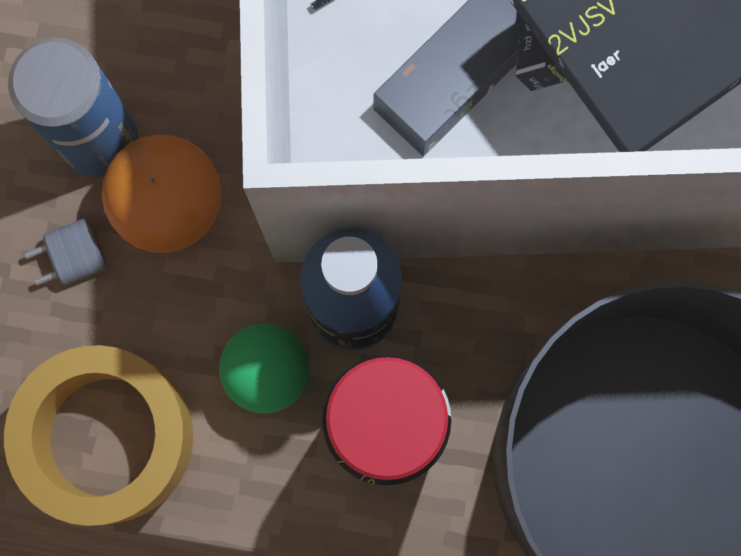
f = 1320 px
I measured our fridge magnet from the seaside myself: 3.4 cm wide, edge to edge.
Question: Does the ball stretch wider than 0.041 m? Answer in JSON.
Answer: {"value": true}

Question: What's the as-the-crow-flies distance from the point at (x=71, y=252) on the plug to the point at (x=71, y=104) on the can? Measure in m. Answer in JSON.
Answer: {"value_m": 0.135}

